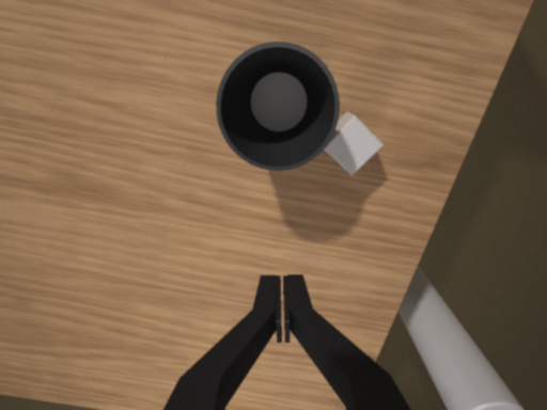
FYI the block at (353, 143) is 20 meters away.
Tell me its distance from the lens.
About 0.256 meters, going by the photo. Is 20 meters a typo?
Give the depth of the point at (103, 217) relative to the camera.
approximately 0.33 meters
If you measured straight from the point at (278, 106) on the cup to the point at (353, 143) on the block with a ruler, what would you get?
approximately 0.077 meters
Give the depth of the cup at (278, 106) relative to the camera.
approximately 0.277 meters
